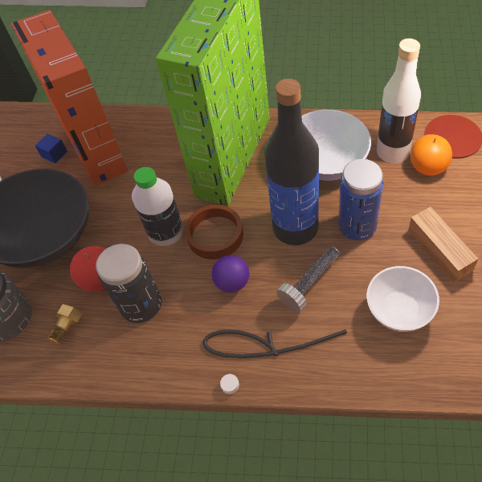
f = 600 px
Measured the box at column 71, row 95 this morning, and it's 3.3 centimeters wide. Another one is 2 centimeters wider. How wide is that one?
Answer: That would be 5.3 centimeters.
